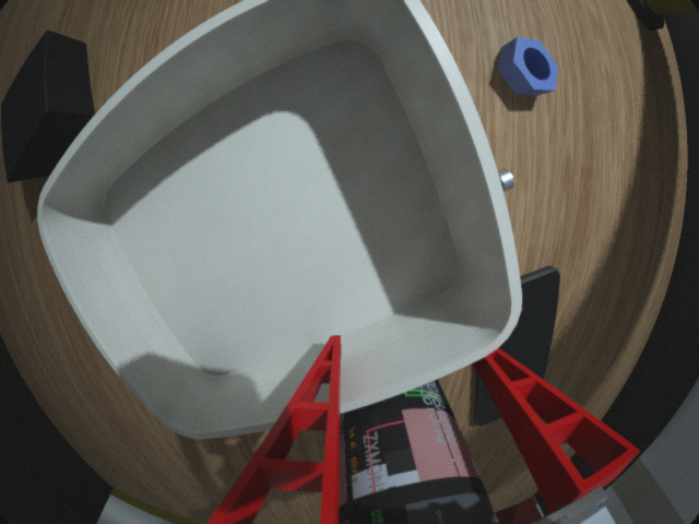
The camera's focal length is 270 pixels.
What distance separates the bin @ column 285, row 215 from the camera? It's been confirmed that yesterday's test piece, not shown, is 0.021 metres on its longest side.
Somewhere near 0.13 metres.

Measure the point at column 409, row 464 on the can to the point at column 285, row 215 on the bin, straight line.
About 0.123 metres.

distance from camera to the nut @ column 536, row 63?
0.1 metres from the camera.

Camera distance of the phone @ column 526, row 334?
I'd say 0.158 metres.

